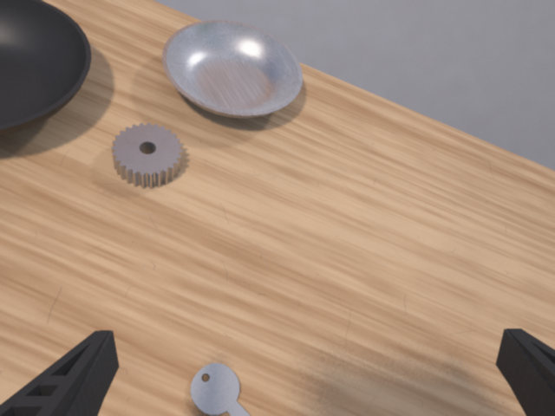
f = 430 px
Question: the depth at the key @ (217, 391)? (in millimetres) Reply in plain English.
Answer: The key @ (217, 391) sits about 205 millimeters away.

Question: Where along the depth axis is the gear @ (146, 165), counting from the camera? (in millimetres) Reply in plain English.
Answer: 253 millimeters, roughly.

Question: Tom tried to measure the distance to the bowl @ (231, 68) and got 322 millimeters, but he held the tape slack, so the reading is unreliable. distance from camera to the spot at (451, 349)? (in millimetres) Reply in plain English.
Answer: About 246 millimeters from the camera.

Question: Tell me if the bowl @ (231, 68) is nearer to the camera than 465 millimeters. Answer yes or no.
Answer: Yes.

